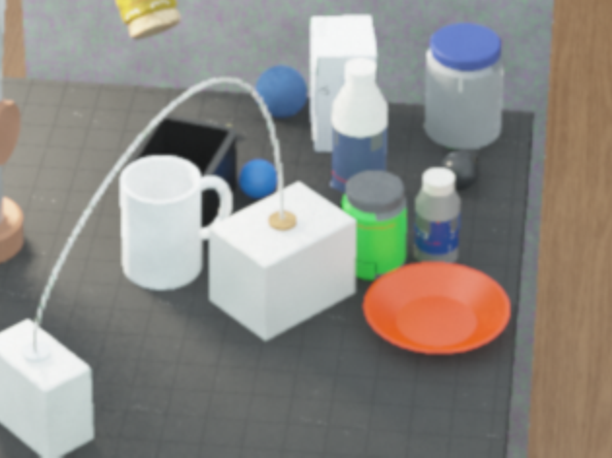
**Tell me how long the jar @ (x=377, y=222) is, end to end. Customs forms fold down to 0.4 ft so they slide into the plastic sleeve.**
0.4 ft

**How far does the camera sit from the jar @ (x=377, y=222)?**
9.9 ft

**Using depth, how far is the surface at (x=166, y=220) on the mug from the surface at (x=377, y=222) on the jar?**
0.7 ft

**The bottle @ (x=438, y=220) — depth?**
10 ft

